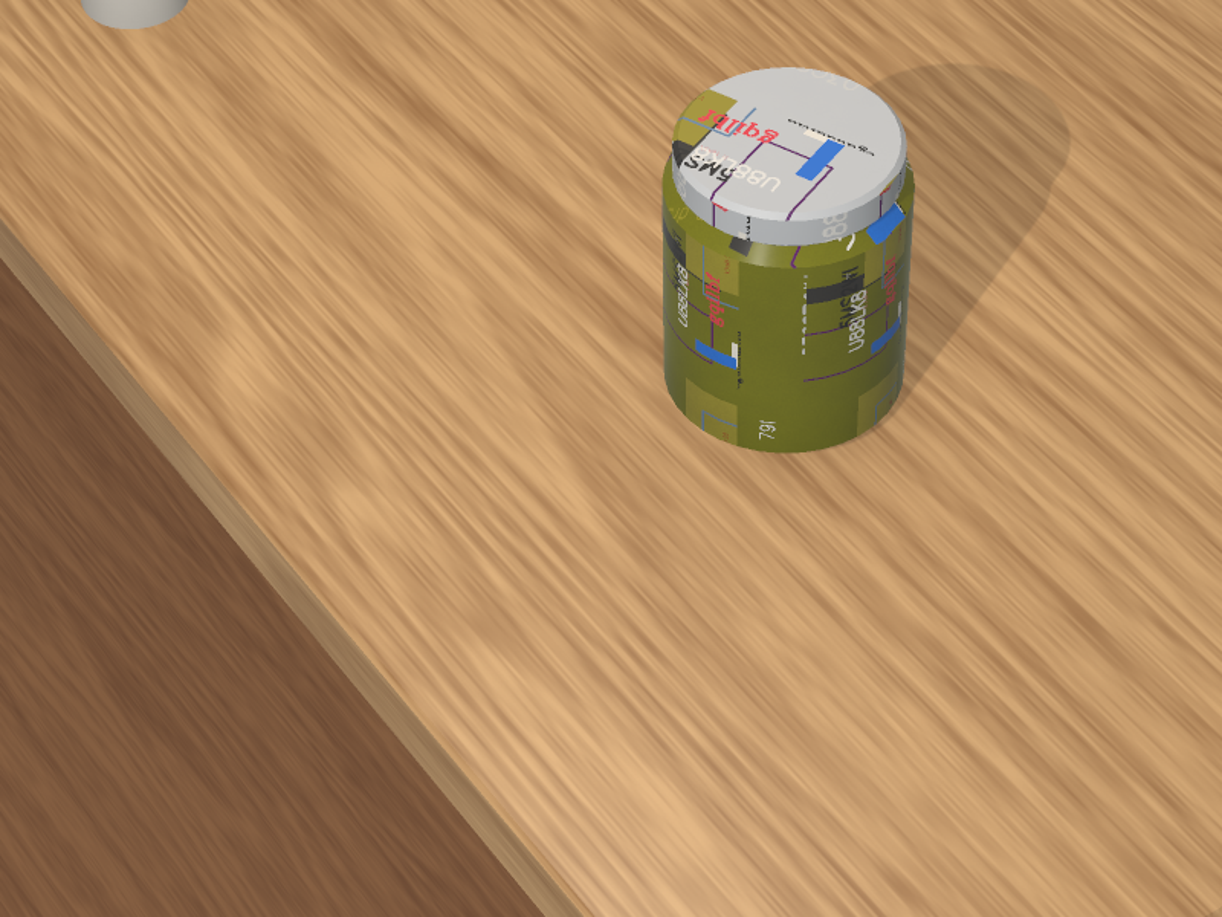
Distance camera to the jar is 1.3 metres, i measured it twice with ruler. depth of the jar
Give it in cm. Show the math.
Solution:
Distance ≈ 130.0 cm (given)
So the depth is 130.0 cm.
